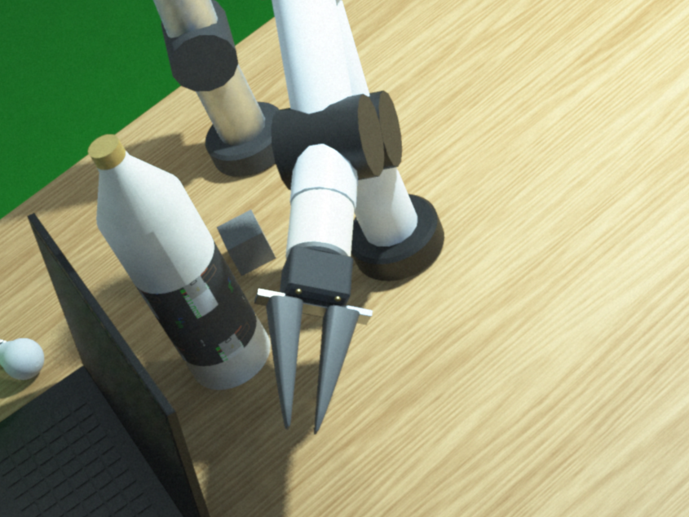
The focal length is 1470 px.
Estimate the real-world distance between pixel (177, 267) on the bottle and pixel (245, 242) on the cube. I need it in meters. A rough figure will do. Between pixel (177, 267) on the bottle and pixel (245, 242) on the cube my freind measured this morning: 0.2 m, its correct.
0.2 m
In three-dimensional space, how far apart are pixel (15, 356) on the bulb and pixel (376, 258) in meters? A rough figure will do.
0.4 m
